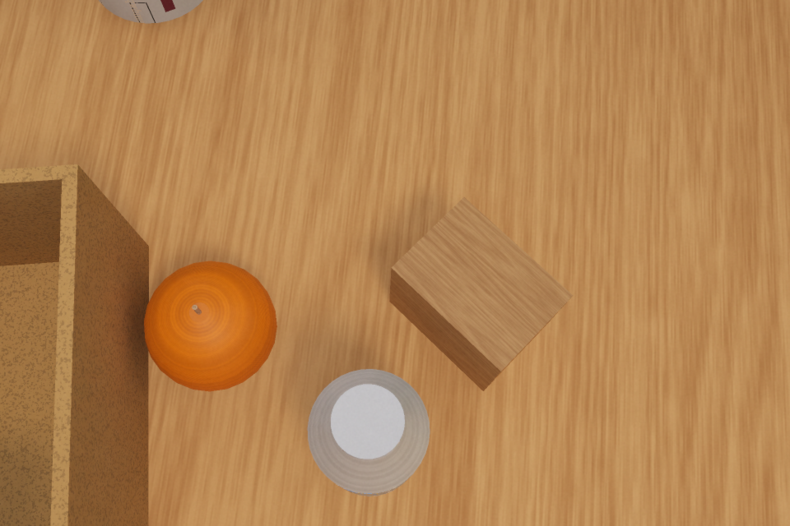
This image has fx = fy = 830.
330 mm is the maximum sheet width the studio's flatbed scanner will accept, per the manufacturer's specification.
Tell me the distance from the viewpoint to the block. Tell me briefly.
Measured from the camera, the block is 409 mm away.
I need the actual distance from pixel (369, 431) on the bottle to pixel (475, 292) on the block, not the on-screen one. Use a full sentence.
The segment joining pixel (369, 431) on the bottle and pixel (475, 292) on the block has a length of 104 mm.
